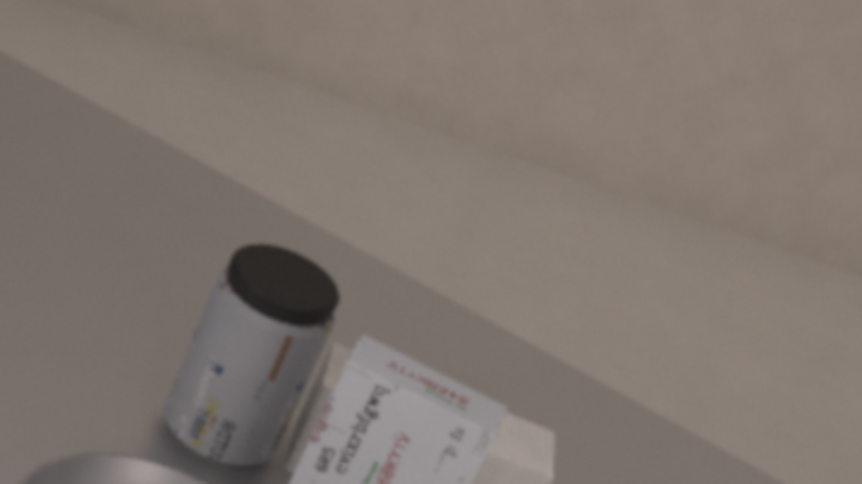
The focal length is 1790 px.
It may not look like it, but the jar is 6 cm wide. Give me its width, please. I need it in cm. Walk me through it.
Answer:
Actual size = 6.0 cm (as stated)
So the width is 6.0 cm.
